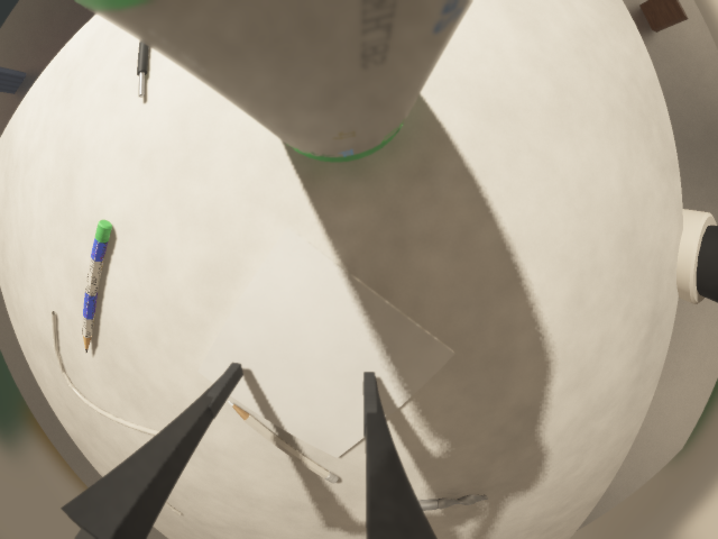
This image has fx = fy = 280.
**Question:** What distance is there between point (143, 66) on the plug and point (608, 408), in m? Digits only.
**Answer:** 0.451

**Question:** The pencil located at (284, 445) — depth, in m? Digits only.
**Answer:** 0.158

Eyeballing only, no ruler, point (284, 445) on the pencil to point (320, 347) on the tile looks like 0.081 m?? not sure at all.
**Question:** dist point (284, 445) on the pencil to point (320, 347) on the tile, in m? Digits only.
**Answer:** 0.085

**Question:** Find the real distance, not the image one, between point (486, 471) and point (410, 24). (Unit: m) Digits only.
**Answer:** 0.269

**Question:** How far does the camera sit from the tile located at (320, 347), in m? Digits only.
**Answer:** 0.141

